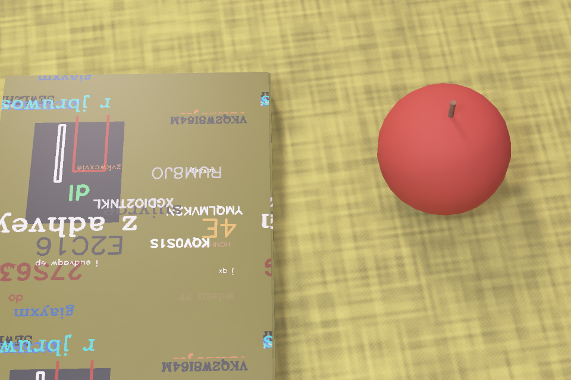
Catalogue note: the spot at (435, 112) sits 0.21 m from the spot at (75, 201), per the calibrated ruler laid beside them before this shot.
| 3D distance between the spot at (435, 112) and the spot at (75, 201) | 0.21 m. |
